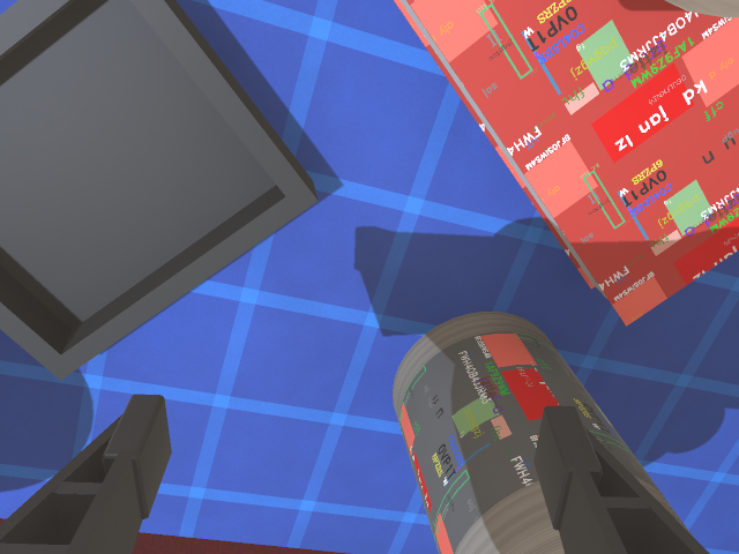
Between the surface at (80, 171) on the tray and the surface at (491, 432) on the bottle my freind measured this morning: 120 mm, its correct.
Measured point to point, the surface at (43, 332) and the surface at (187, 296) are 38 mm apart.
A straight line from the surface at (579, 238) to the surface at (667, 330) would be 71 mm long.
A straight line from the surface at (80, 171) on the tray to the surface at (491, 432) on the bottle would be 120 mm long.
